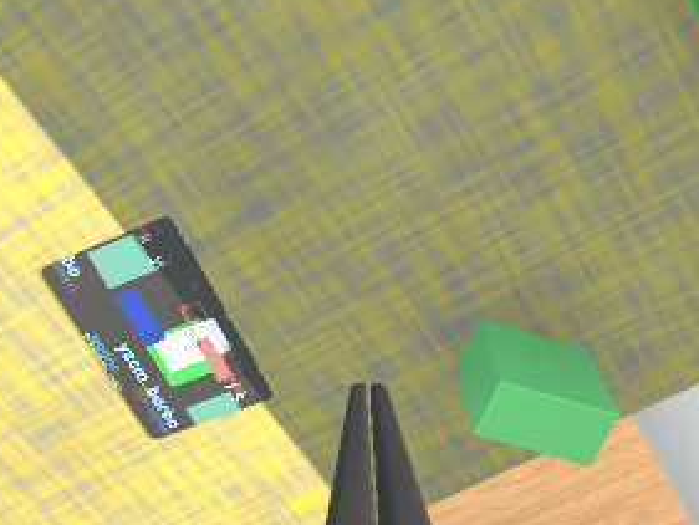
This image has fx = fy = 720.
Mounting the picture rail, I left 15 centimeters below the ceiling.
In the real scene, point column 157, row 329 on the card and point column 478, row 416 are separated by 11.9 centimeters, point to point.
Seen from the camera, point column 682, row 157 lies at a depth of 24.6 centimeters.
